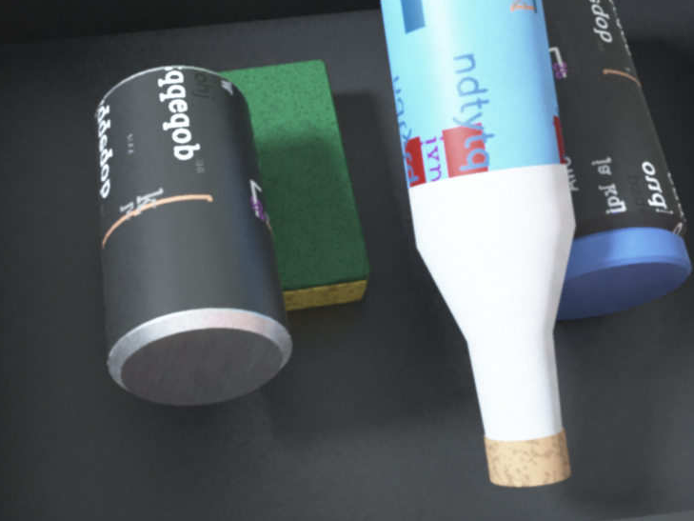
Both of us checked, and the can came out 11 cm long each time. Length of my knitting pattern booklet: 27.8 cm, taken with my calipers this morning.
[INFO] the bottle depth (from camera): 28.4 cm.
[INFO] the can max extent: 11 cm.
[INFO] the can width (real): 5.2 cm.
